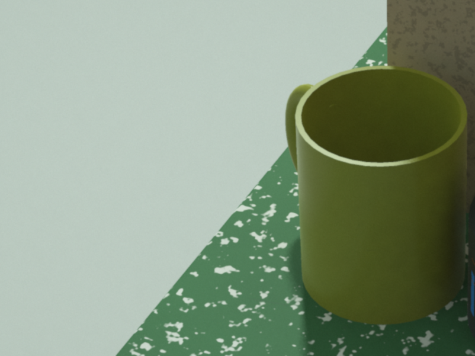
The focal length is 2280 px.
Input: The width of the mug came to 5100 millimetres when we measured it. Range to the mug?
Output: around 1173 millimetres
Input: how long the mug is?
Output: around 138 millimetres
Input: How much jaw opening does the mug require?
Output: About 88 millimetres, going by the photo. Is 5100 millimetres a typo?
